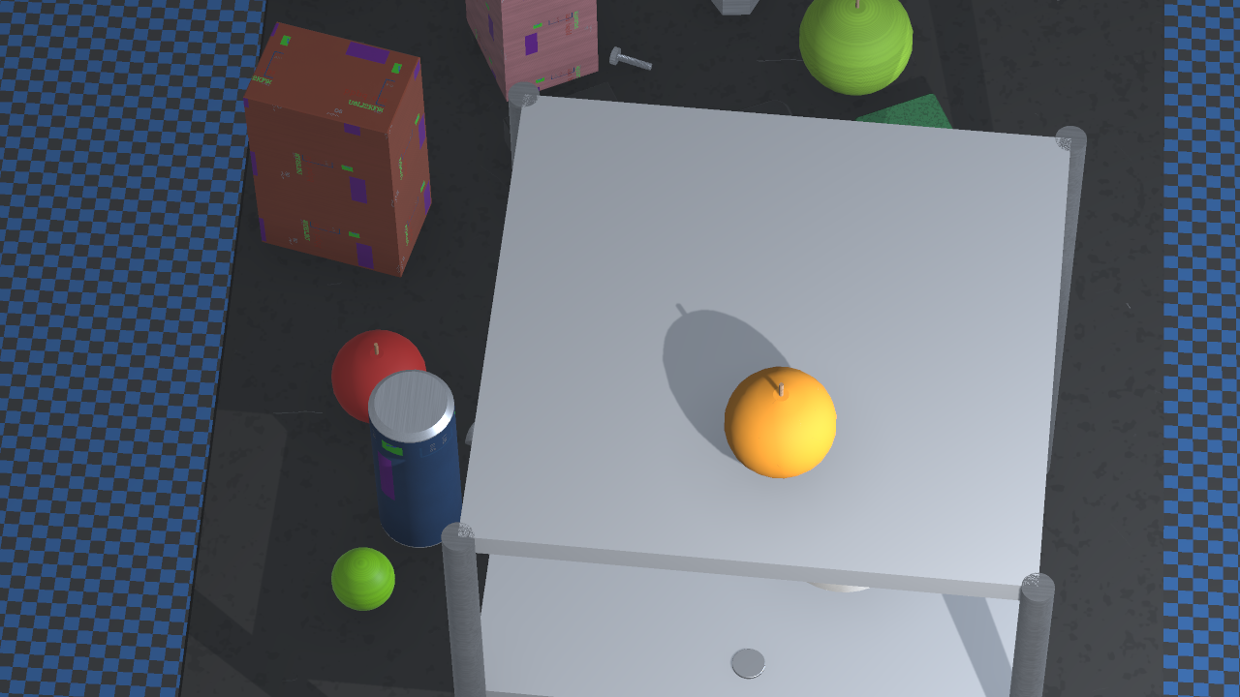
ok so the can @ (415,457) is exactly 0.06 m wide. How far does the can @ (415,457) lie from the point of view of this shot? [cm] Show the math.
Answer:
Real span = 6.0 cm (from the question)
Opposite edges: (374, 462), (457, 455)
Apparent span = √((457 - 374)² + (462 - 455)²) = 83 px
Focal length ≈ 4920 px
Distance = focal length · real span / apparent span = 4920 · 6.0 / 83 = 355.7 cm
